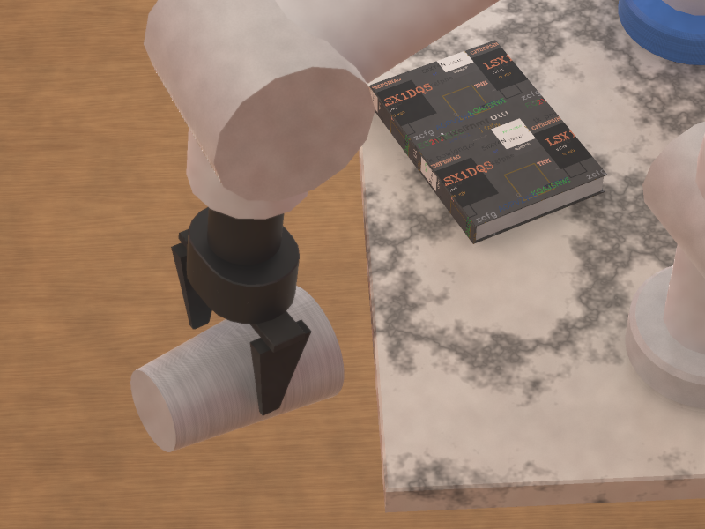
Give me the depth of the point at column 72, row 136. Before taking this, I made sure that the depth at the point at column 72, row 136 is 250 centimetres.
250 centimetres
